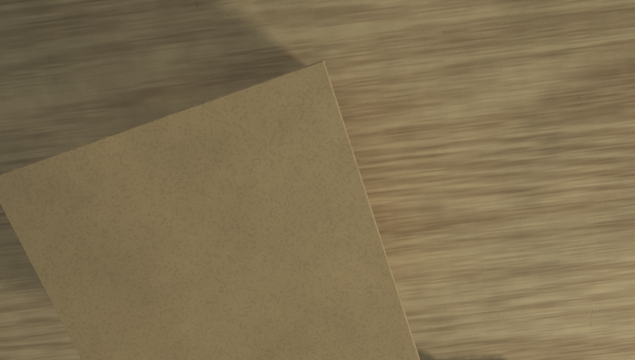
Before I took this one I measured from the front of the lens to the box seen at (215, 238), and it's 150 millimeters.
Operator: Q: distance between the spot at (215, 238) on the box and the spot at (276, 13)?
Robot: 132 millimeters
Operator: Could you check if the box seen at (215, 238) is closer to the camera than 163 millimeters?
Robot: yes
